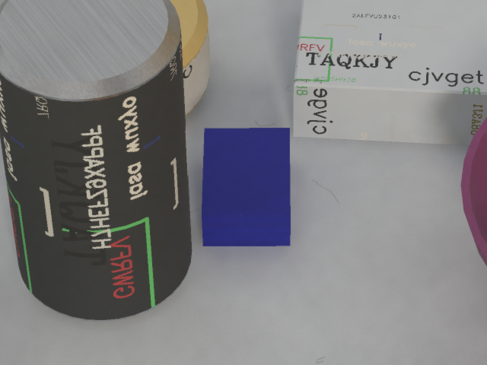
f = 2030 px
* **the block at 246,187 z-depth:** 77.1 cm
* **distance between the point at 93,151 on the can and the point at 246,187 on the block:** 10.5 cm
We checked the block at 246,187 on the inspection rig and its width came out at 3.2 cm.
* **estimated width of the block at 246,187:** 3.2 cm
